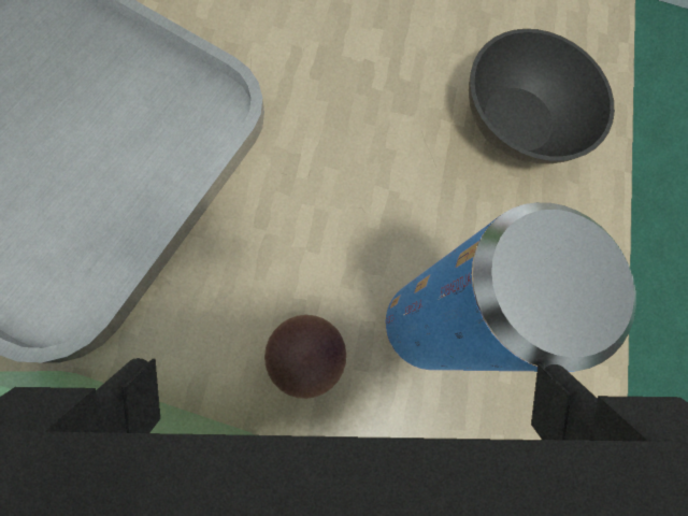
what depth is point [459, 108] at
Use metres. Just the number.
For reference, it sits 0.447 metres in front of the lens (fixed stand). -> 0.447
